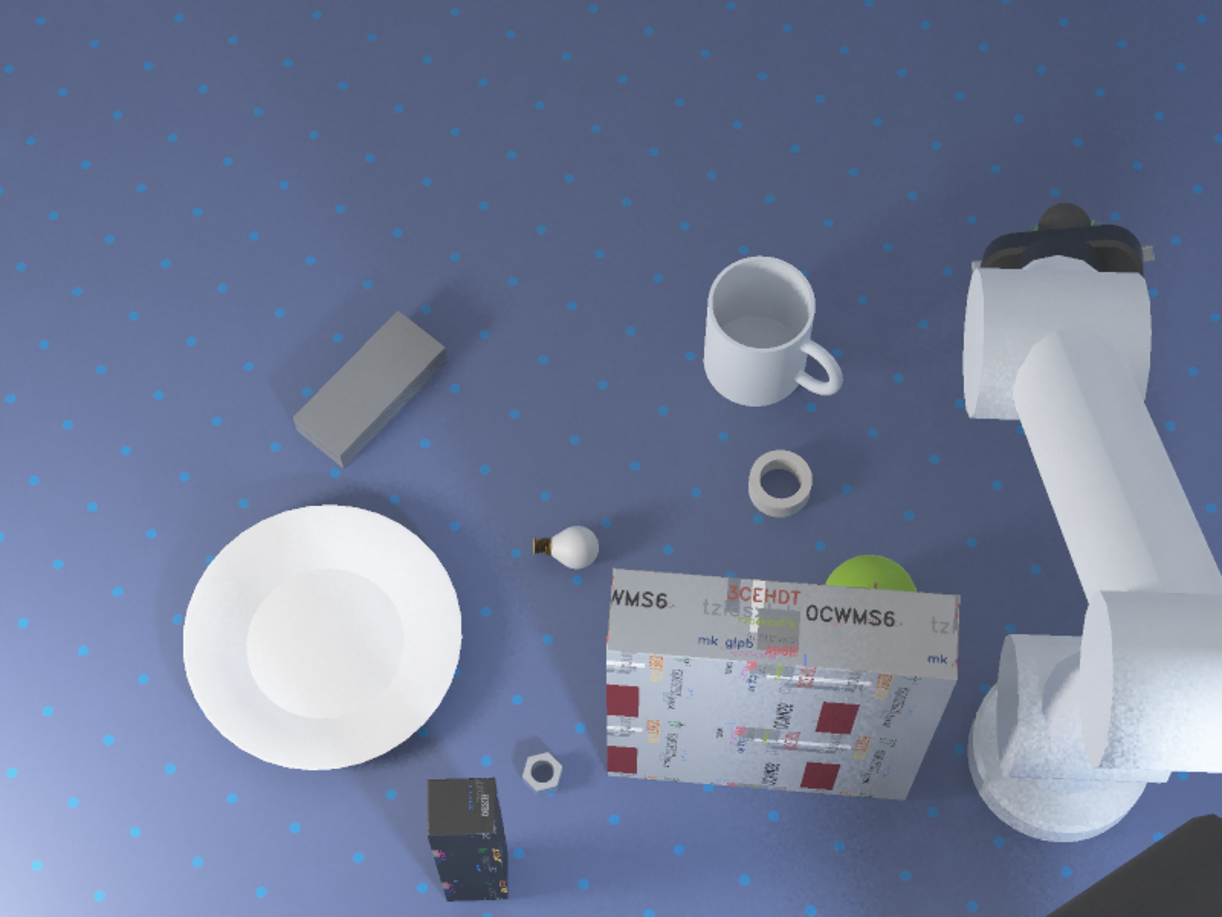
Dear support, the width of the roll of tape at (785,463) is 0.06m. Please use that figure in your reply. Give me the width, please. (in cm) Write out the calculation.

True size = 6.0 cm (given)
Answer: 6.0 cm
